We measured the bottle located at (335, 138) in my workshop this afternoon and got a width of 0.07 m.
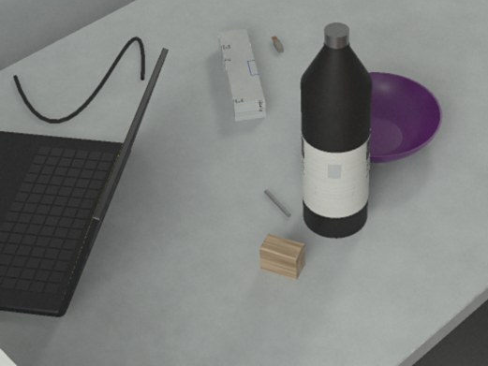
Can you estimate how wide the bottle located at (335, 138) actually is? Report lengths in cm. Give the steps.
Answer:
Physical span ≈ 7.0 cm (as stated)
So the width is 7.0 cm.
